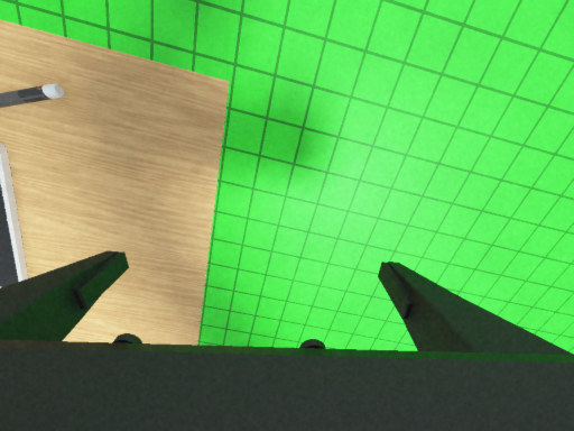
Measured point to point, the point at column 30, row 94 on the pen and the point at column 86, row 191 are 7.2 cm apart.
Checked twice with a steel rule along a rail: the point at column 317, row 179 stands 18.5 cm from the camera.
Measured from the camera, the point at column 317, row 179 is 18.5 cm away.
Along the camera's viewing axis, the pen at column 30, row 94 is 15.5 cm out.
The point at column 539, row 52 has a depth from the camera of 15 cm.
